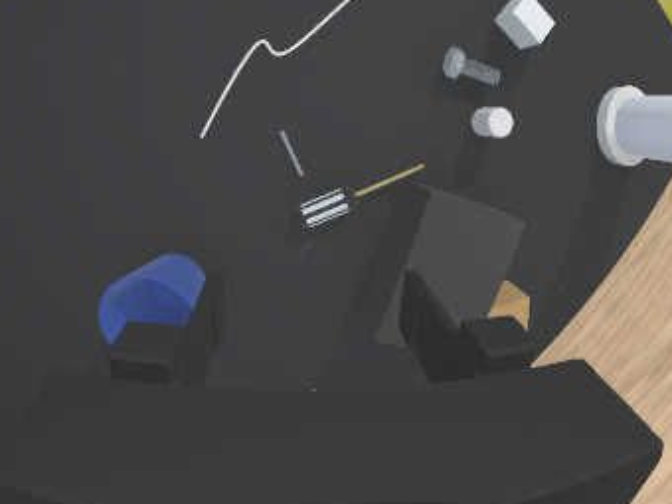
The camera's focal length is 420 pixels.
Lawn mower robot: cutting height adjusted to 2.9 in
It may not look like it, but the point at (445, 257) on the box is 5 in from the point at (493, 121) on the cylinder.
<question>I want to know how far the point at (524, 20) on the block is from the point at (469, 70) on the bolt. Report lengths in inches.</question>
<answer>approximately 2.9 in</answer>
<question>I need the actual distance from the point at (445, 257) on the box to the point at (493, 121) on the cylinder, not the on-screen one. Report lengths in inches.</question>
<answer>5 in</answer>
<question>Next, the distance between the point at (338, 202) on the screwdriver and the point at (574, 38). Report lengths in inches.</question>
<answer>approximately 12.5 in</answer>
